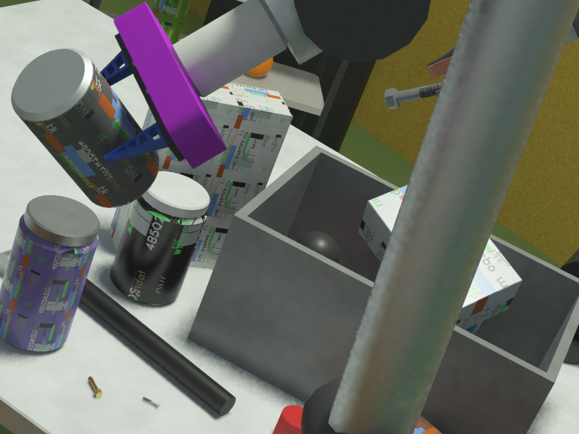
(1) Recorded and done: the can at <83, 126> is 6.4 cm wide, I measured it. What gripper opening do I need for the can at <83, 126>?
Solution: 6.4 cm
